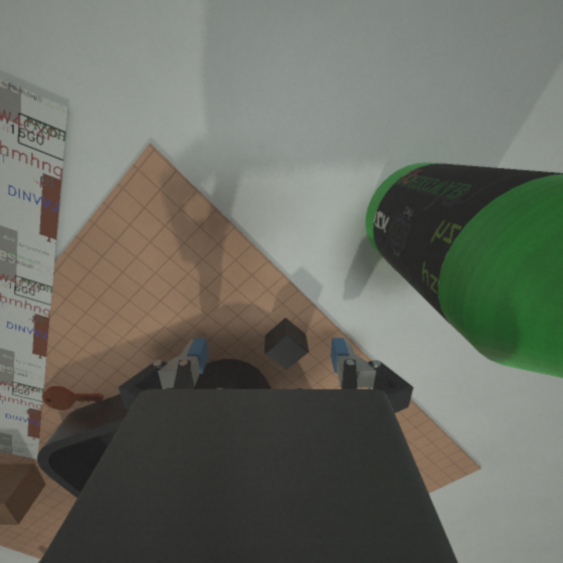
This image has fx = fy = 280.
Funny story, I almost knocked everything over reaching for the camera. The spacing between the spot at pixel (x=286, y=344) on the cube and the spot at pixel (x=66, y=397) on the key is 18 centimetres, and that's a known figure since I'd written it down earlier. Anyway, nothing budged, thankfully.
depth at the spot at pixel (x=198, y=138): 15 centimetres
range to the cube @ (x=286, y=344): 18 centimetres
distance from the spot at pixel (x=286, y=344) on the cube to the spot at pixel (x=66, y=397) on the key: 18 centimetres
